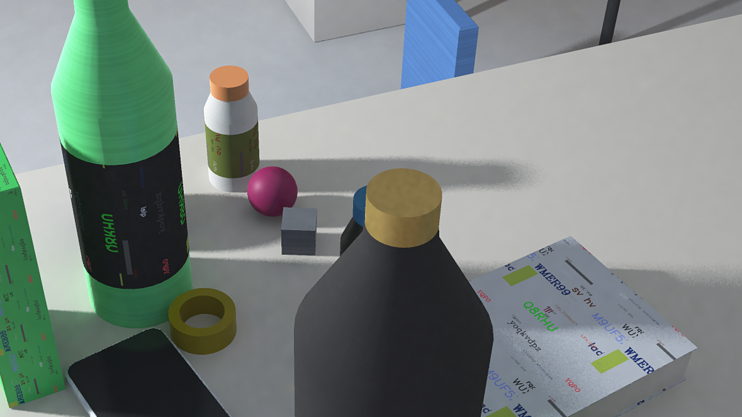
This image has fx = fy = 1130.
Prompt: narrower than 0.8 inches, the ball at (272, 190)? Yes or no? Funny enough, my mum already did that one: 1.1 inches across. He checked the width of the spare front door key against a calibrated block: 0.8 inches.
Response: No

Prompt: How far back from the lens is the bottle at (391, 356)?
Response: The camera is 13.1 inches from the bottle at (391, 356).

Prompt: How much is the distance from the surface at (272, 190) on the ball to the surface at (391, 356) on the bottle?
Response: It comes to 12.2 inches.

